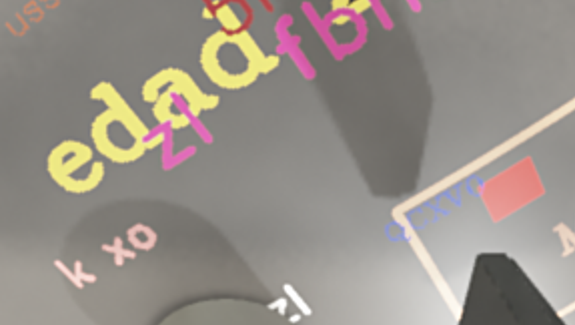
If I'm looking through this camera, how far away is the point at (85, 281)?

12.2 cm.

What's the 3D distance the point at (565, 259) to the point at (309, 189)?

6.4 cm.

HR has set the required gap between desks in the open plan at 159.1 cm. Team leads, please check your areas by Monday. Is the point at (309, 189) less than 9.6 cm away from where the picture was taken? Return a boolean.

False

